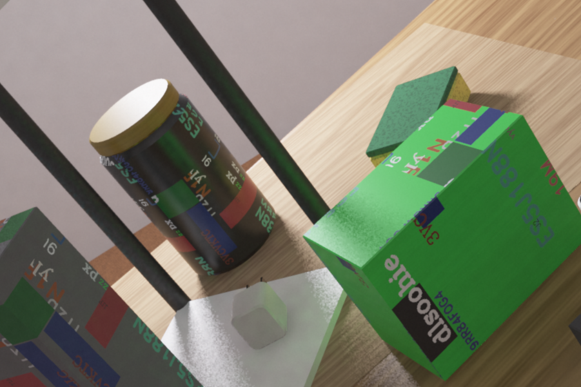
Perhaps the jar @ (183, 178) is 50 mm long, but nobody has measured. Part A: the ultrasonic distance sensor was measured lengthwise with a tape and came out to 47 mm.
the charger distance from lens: 720 mm
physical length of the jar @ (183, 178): 166 mm
